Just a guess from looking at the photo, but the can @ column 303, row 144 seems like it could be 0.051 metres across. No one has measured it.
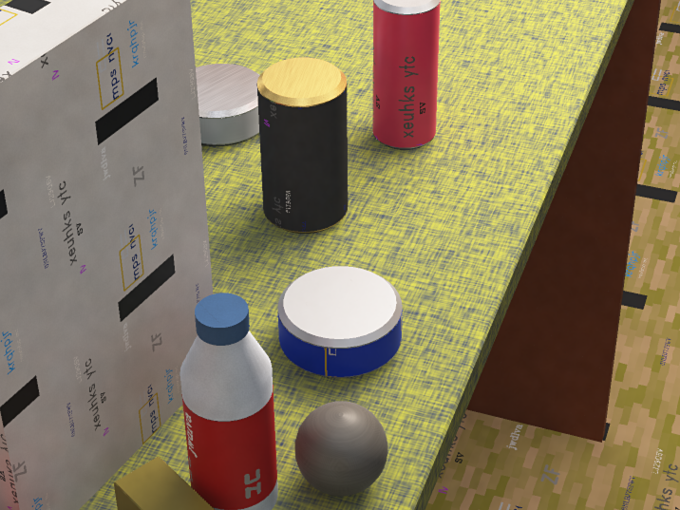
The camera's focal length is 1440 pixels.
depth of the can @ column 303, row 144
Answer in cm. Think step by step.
Actual size ≈ 6.4 cm
Opposite edges: (261, 146), (347, 144)
Size in pixels = √((347 − 261)² + (146 − 144)²) = 86 px
Distance from the camera = focal length × actual size / size in pixels = 1440 × 6.4 / 86 = 107.2 cm
